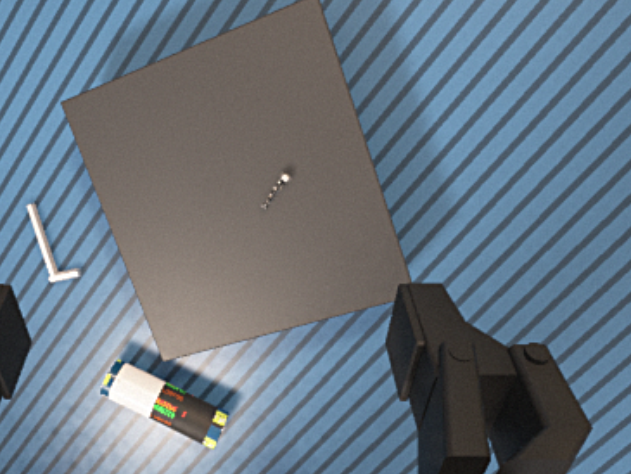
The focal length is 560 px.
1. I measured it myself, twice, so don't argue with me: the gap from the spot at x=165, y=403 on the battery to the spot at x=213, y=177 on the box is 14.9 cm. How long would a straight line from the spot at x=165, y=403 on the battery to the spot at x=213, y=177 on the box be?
It comes to 14.9 cm.
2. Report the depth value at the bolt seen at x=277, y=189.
Depth: 27.3 cm.
